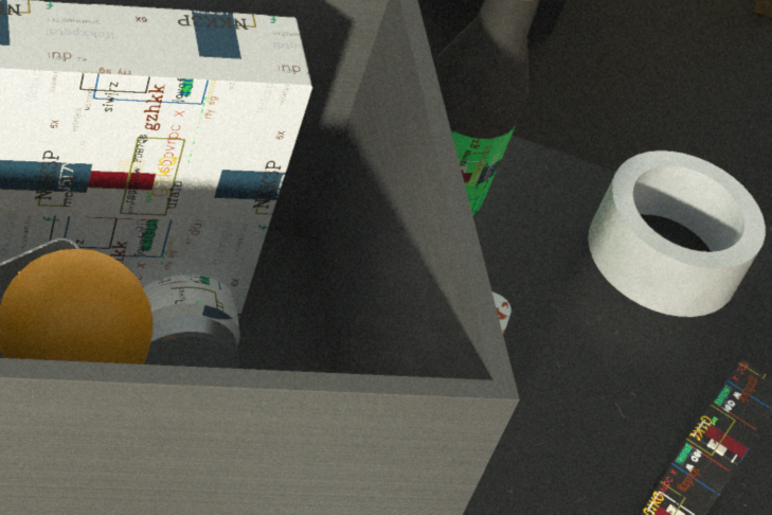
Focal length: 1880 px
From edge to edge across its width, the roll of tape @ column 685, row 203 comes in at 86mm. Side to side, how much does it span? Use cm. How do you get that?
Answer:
Real size = 8.6 cm (from the question)
So the width is 8.6 cm.
